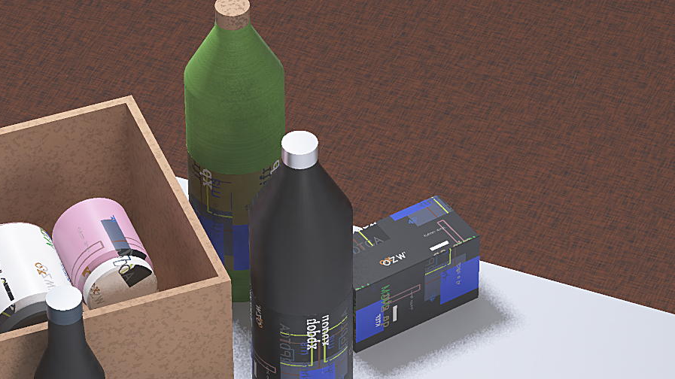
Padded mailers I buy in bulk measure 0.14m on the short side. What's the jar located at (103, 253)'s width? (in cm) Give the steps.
Depth ≈ 329.7 cm
Edge pixels: (67, 272), (138, 237)
Size in the image = √((138 - 67)² + (272 - 237)²) = 79 px
Focal length ≈ 3830 px
Real size = depth × size in the image / focal length = 329.7 × 79 / 3830 = 6.8 cm
